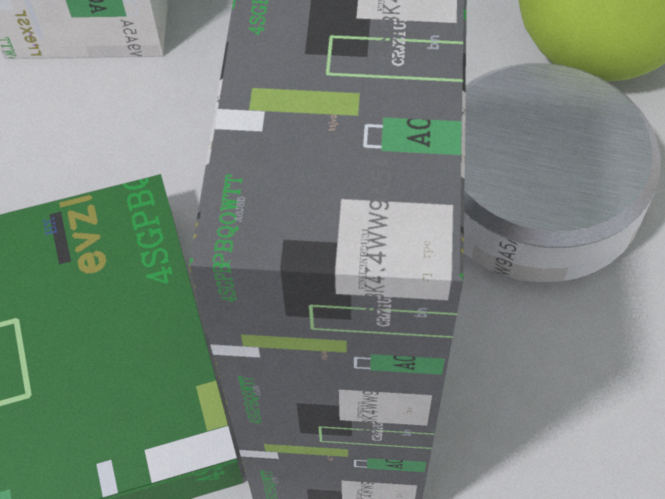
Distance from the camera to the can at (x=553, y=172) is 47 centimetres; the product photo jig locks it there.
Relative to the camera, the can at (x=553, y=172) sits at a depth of 47 centimetres.
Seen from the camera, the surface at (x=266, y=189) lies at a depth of 27 centimetres.
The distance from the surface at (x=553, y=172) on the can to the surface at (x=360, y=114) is 21 centimetres.
